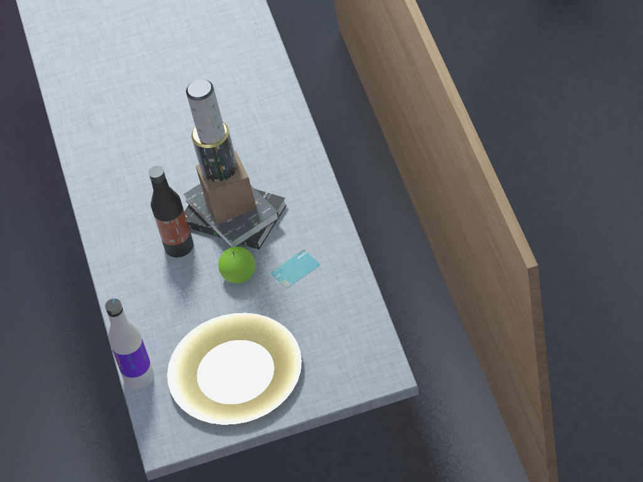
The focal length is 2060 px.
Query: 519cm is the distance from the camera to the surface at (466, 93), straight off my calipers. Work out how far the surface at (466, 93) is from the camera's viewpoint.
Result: 519cm
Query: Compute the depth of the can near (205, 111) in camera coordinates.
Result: ~384cm
